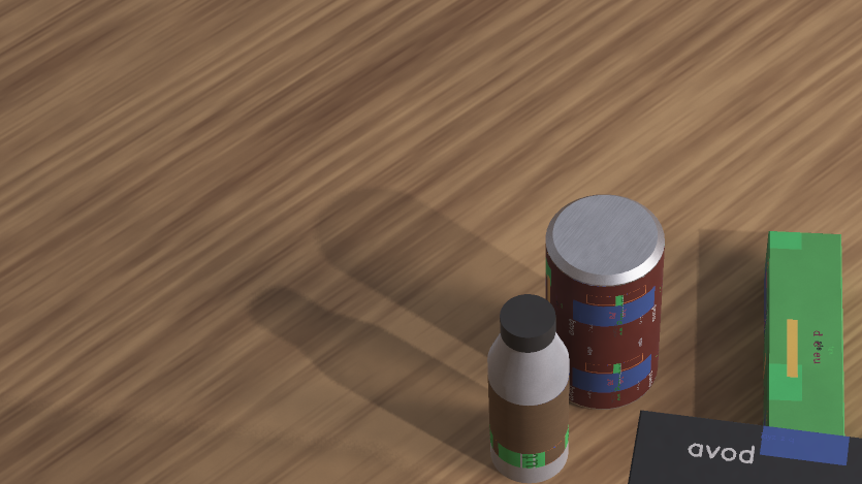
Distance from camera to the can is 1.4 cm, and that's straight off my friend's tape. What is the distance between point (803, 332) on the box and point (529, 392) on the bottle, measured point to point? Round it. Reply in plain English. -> Looks like 0.2 m.
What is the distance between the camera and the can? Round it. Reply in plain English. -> About 1.4 m, going by the photo. Is 1.4 cm a typo?
